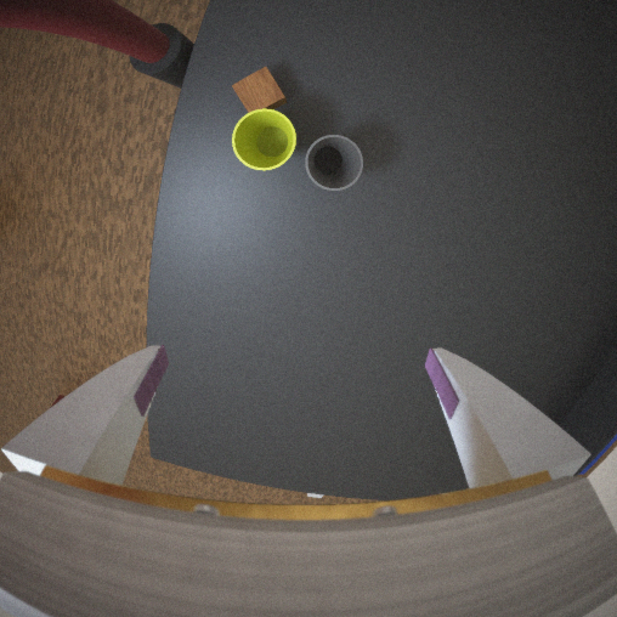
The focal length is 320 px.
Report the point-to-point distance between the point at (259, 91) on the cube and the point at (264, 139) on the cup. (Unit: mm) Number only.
82

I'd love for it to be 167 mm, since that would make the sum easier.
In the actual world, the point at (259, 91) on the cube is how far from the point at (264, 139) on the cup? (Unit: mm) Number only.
82

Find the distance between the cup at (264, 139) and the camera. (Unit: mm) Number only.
435

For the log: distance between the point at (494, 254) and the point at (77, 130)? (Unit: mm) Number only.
1678

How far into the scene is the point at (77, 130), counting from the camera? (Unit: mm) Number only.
1073

